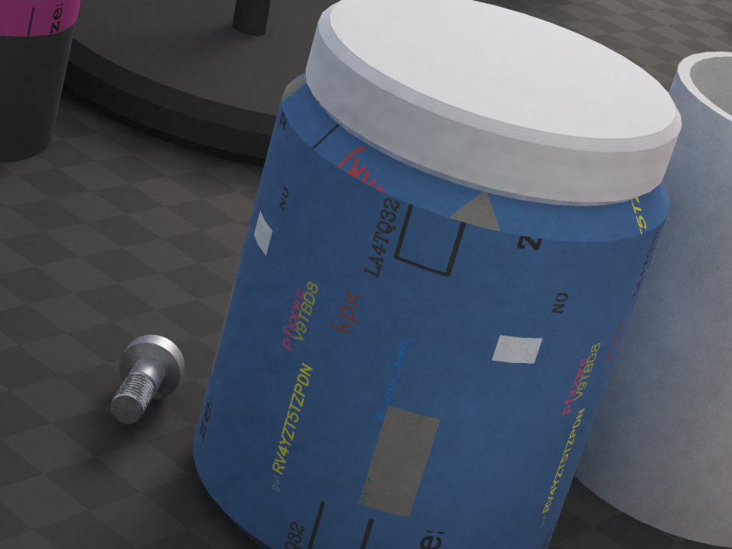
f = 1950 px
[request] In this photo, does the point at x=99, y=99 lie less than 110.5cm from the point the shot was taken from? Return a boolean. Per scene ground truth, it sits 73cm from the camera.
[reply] true
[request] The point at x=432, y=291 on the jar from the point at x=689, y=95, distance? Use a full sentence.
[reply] Taking depth into account, the point at x=432, y=291 on the jar and the point at x=689, y=95 are 12.5cm apart.
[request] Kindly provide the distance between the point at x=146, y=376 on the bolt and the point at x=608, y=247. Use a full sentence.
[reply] In the real scene, the point at x=146, y=376 on the bolt and the point at x=608, y=247 are separated by 14.9cm, point to point.
